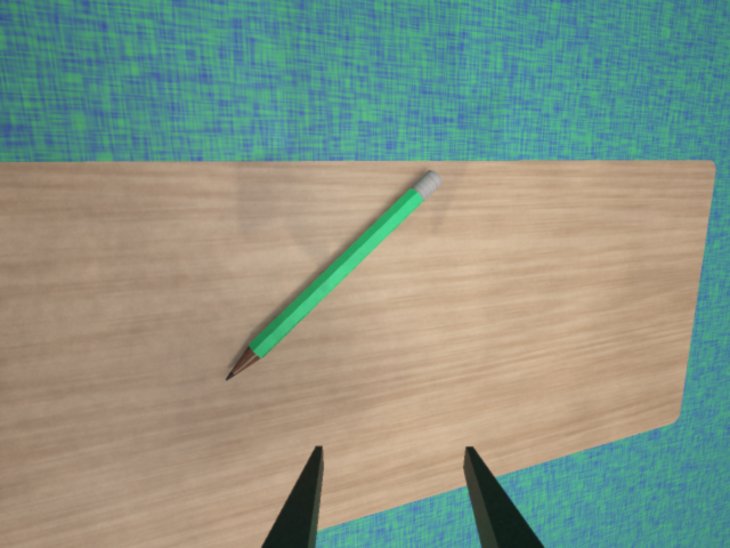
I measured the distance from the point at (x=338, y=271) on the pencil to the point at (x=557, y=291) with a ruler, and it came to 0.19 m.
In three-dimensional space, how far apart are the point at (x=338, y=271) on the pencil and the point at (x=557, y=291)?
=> 0.19 m
